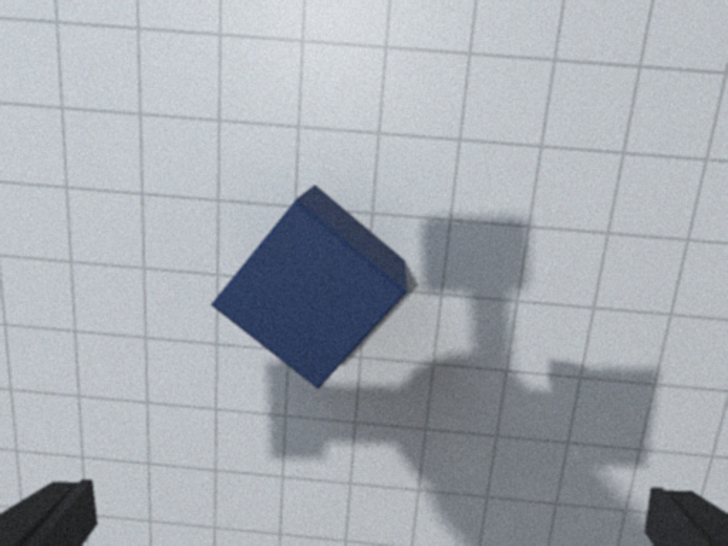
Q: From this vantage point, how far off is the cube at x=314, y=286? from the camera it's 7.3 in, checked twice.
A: 7.3 in
